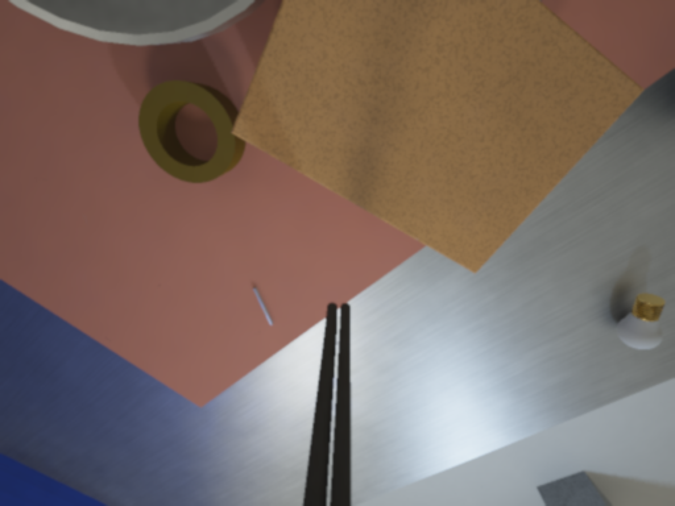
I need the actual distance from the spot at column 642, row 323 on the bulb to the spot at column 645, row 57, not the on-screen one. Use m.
approximately 0.164 m

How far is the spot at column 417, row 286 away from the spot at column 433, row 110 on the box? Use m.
approximately 0.143 m

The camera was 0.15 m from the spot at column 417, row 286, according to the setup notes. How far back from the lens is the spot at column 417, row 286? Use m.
0.15 m

